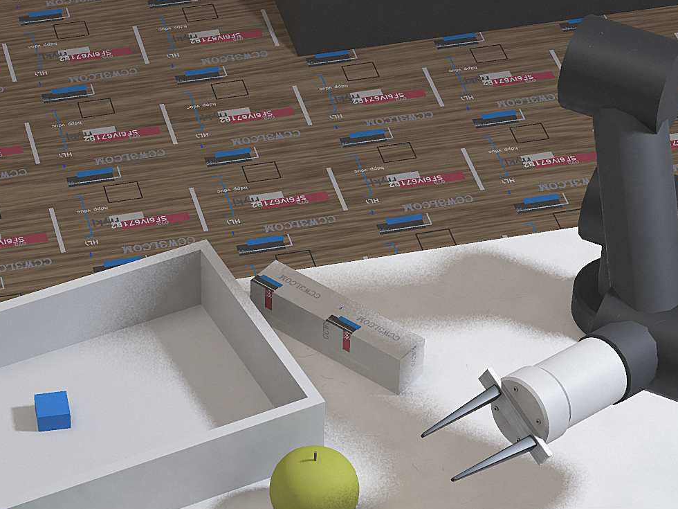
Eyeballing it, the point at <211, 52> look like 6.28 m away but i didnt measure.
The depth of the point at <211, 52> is 4.62 m.
